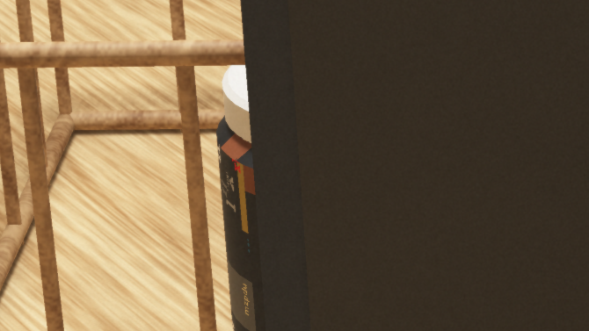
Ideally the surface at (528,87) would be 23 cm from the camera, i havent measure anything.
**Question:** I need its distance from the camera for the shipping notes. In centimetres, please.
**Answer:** 50.4 cm

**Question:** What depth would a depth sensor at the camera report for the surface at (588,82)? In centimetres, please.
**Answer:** 50.1 cm

